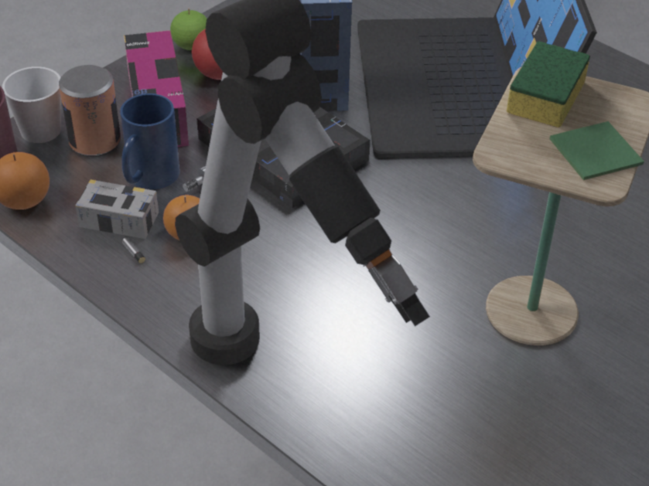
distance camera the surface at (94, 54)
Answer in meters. 3.31 meters
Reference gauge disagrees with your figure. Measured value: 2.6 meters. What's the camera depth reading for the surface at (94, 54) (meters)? 2.6 meters
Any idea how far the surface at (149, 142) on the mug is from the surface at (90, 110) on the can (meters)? 0.09 meters
